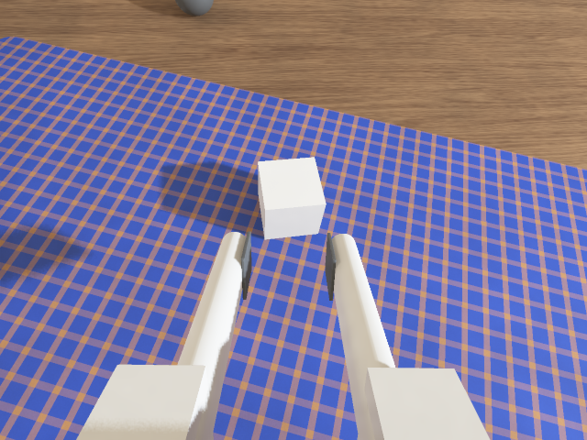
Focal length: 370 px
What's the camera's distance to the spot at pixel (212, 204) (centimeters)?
Approximately 28.6 cm.
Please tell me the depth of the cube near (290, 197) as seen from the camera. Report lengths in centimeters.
Approximately 24.6 cm.
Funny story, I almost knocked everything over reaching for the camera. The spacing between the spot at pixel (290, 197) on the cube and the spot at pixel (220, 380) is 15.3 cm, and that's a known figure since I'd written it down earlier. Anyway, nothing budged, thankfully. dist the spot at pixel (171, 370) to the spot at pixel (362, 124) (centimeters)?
Approximately 29.9 cm.
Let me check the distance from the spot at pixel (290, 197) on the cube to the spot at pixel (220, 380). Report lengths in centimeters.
15.3 cm.
